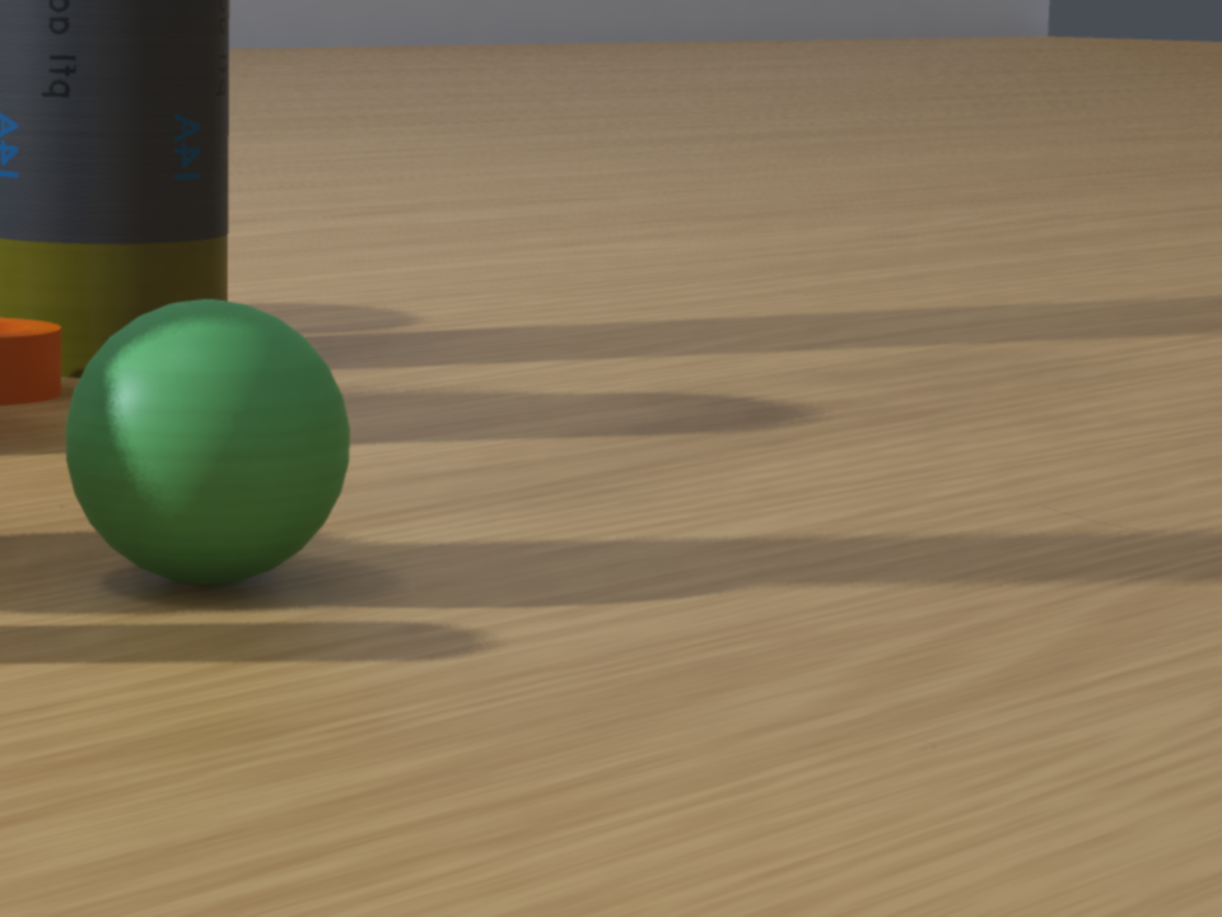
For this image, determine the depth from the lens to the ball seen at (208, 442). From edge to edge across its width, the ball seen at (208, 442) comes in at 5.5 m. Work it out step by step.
5.5 m can't be right, so I'll go by the picture.
True span: about 5.5 cm
Edge pixels: (66, 441), (349, 441)
Span in pixels = 349 - 66 = 283 px
Focal length: about 3120 px
Depth = focal length * true span / span in pixels = 3120 * 5.5 / 283 = 60.6 cm
